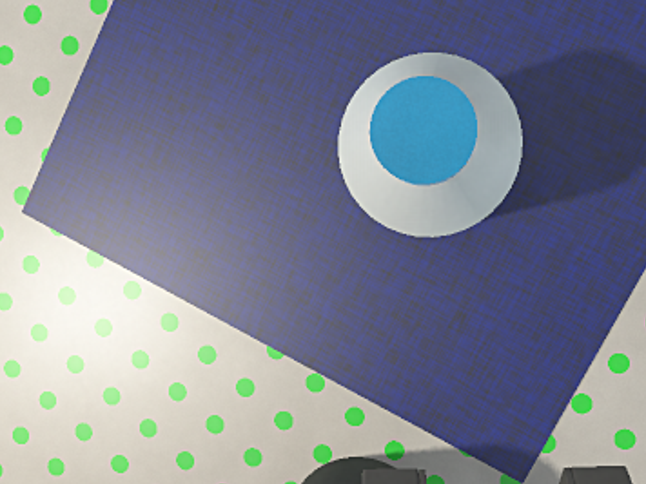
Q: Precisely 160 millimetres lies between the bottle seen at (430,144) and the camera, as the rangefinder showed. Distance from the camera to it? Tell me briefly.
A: According to the information above, 160 millimetres.
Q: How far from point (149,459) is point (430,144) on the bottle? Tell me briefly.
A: It comes to 211 millimetres.
